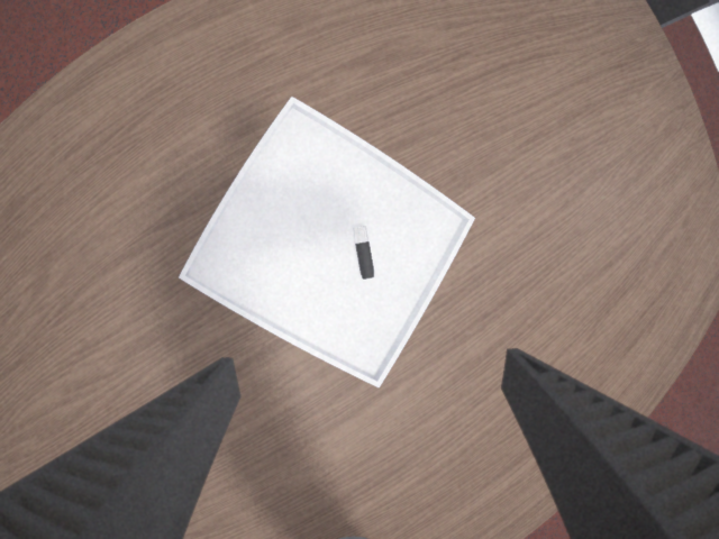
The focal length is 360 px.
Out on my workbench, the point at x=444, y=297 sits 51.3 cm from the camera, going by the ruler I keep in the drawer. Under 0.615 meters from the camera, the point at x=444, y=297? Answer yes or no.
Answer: yes
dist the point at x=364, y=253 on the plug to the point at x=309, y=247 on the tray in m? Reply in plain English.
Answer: Straight-line distance, the point at x=364, y=253 on the plug to the point at x=309, y=247 on the tray: 0.072 meters.
